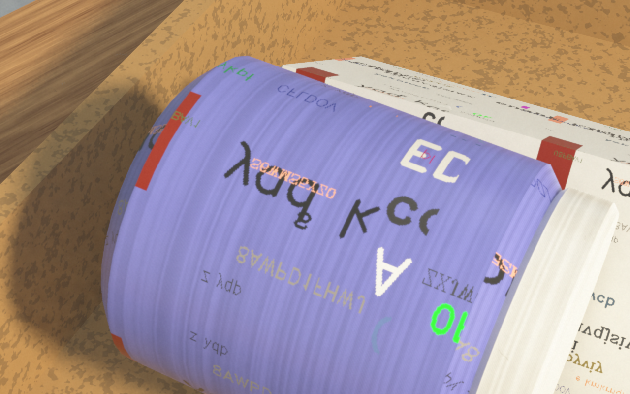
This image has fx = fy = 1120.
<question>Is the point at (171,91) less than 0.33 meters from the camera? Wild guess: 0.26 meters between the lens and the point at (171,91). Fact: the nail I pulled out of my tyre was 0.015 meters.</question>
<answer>No.</answer>
